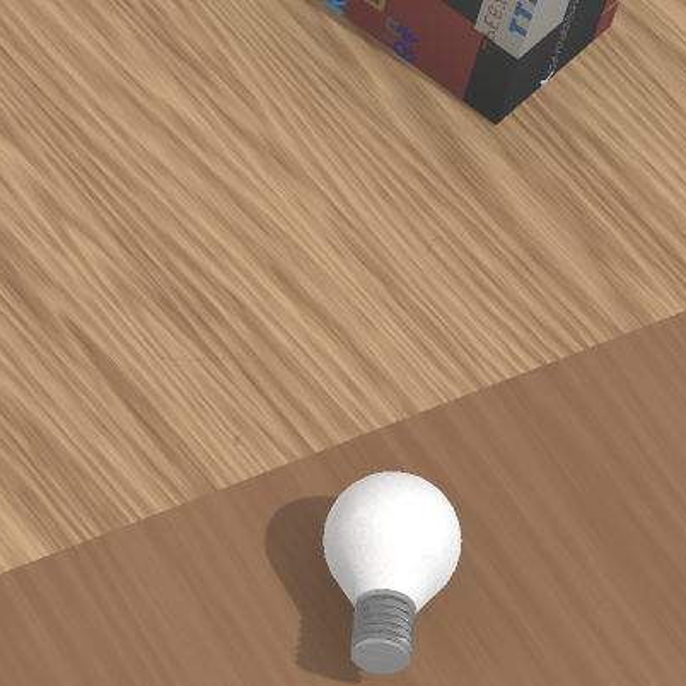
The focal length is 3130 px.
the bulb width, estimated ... 2.8cm
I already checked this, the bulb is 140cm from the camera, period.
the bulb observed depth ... 140cm
